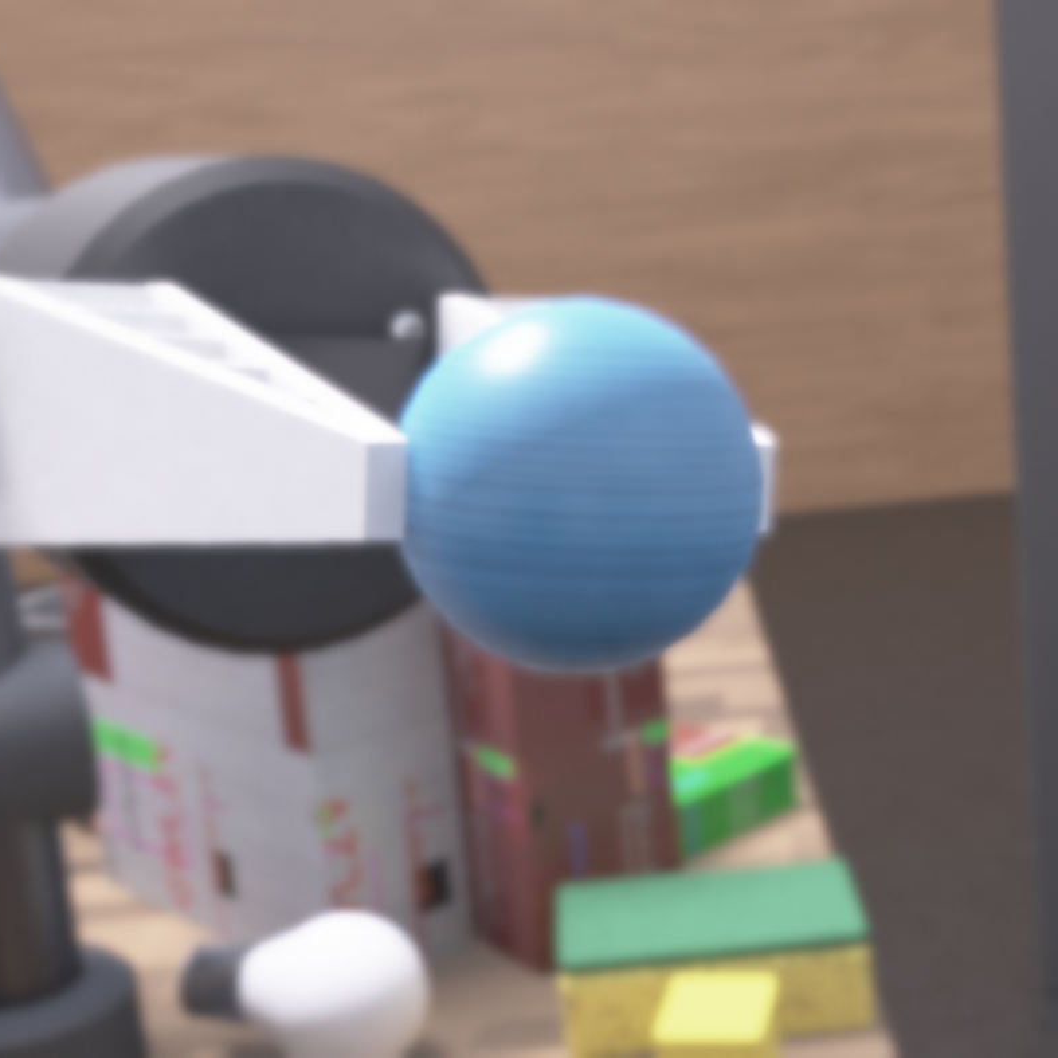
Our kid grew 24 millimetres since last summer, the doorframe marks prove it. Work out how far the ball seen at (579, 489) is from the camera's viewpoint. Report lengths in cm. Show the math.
Actual size ≈ 3.7 cm
Endpoints: (406, 486), (762, 490)
Size in the image = √((762 − 406)² + (490 − 486)²) = 356 px
Focal length ≈ 2200 px
Depth = focal length × actual size / size in the image = 2200 × 3.7 / 356 = 22.9 cm
